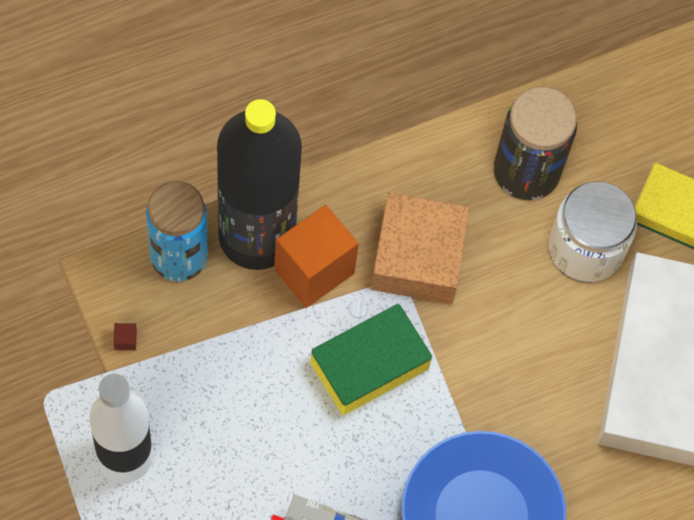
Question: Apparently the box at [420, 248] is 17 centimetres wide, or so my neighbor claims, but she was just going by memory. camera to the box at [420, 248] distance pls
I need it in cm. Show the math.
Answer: Physical size ≈ 9.3 cm
Endpoints: (379, 241), (461, 255)
Apparent size = √((461 - 379)² + (255 - 241)²) = 83 px
Focal length ≈ 2080 px
Distance from the camera = focal length × physical size / apparent size = 2080 × 9.3 / 83 = 233.1 cm
